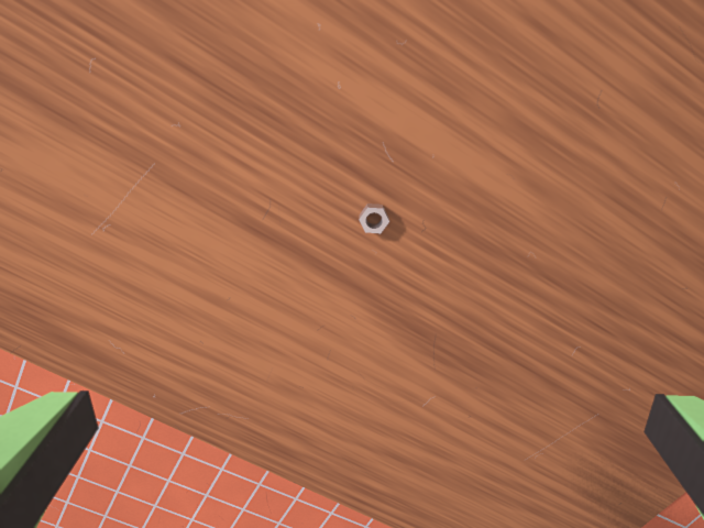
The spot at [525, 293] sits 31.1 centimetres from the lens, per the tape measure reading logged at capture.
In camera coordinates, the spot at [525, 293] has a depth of 31.1 centimetres.
